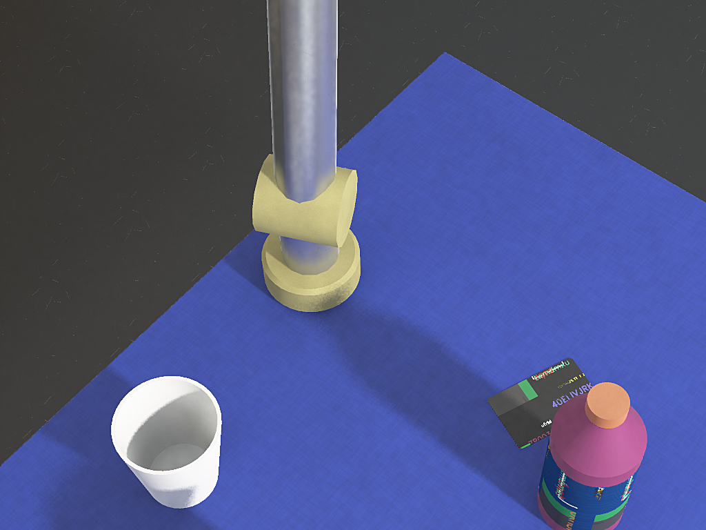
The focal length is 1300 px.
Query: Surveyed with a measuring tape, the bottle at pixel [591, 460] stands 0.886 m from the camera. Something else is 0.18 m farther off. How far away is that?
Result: 1.066 m
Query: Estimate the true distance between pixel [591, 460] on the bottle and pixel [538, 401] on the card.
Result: roughly 0.164 m
